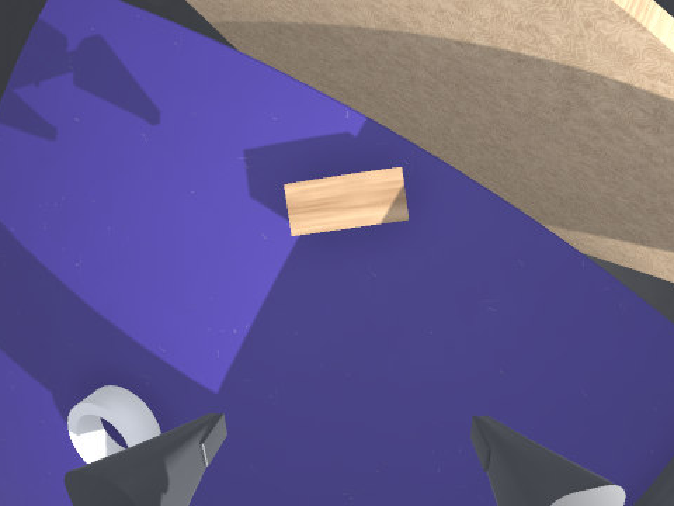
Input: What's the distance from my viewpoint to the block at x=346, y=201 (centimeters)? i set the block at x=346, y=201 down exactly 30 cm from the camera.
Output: 30 cm
